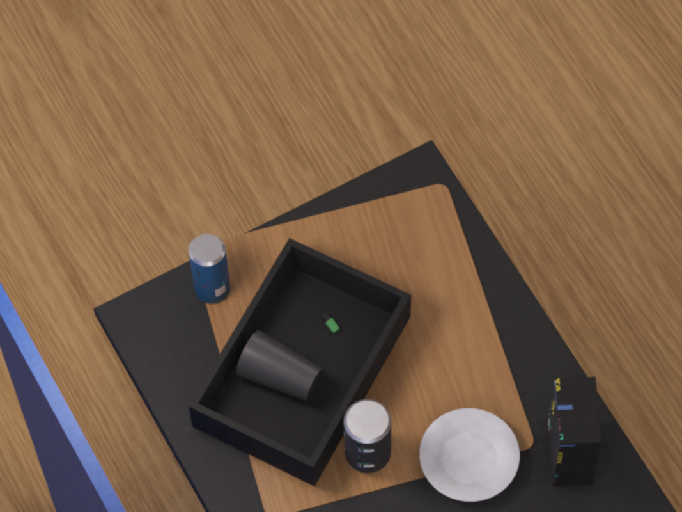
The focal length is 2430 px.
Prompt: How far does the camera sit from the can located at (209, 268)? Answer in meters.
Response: 3.48

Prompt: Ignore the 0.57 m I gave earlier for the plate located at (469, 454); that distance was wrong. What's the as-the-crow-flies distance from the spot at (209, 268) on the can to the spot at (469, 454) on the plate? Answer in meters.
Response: 0.46

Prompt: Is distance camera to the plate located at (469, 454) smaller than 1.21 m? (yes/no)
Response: no

